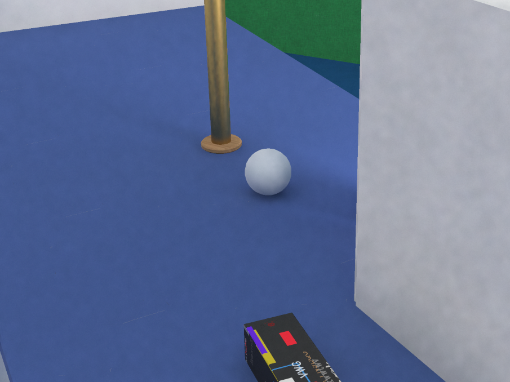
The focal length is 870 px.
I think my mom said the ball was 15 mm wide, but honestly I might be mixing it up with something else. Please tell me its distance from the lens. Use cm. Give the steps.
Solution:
Physical span ≈ 5.5 cm
Endpoints: (244, 172), (291, 172)
Apparent span = 291 - 244 = 47 px
Depth = focal length × physical span / apparent span = 870 × 5.5 / 47 = 101.8 cm
